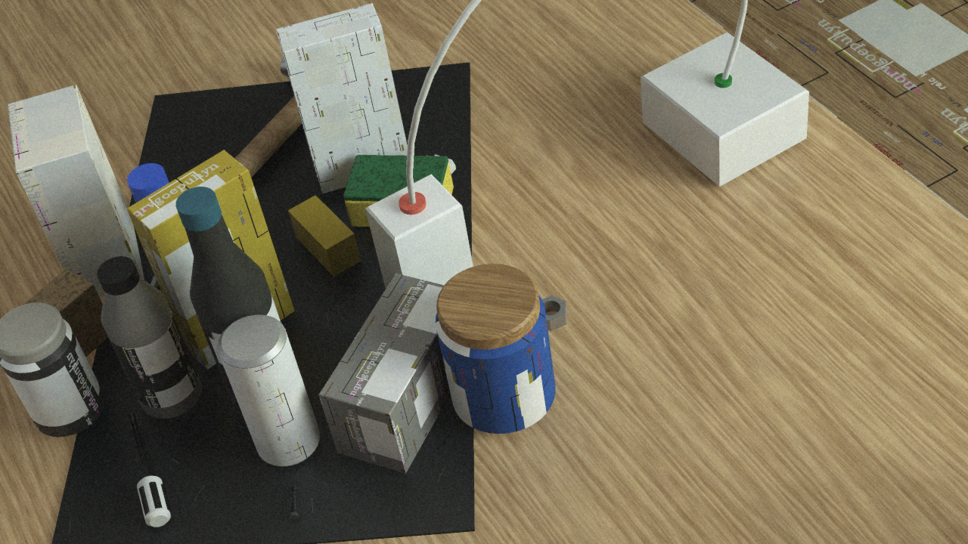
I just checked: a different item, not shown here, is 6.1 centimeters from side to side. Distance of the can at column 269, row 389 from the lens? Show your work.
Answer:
Real size ≈ 5.1 cm
Opposite edges: (238, 401), (301, 380)
Size in the image = √((301 - 238)² + (401 - 380)²) = 66 px
Focal length ≈ 1430 px
Distance from the camera = focal length × real size / size in the image = 1430 × 5.1 / 66 = 110.5 cm
